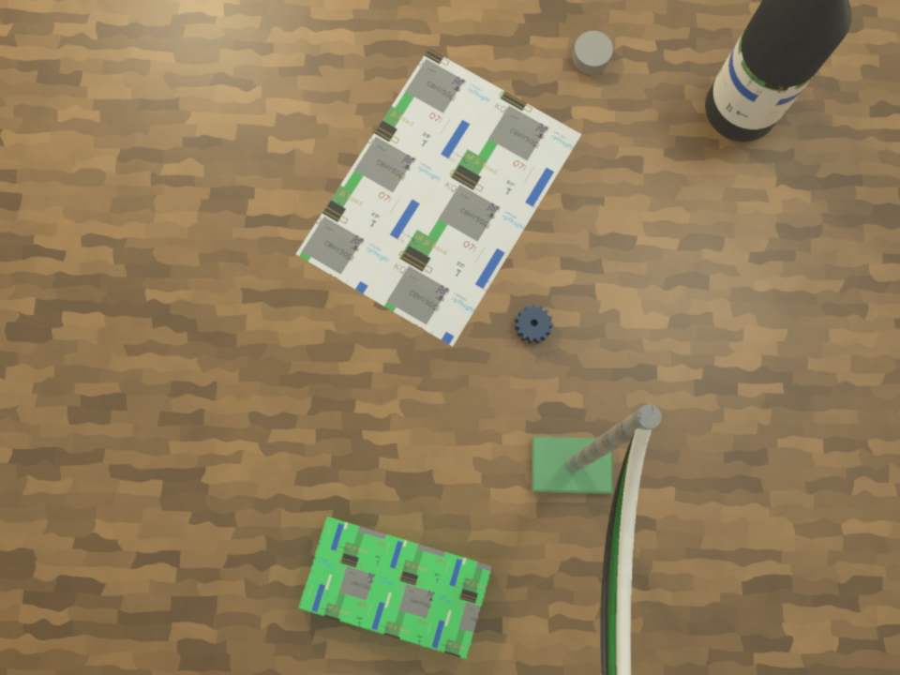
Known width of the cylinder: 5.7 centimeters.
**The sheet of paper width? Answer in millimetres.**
271mm

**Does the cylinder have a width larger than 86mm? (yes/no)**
no

